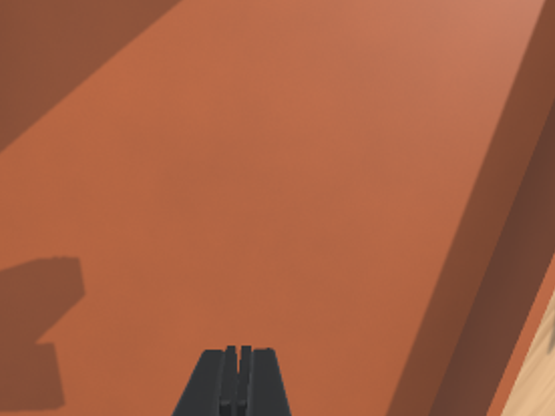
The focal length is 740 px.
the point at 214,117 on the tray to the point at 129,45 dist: 3.4 cm
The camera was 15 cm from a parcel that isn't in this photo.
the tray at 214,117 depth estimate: 23.7 cm
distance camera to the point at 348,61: 23.2 cm
